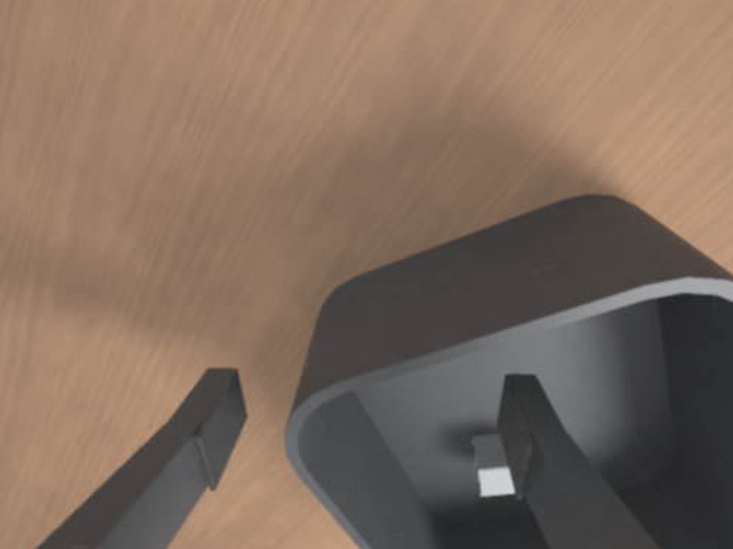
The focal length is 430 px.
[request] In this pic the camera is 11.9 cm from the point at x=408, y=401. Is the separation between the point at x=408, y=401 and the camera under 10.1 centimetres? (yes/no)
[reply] No
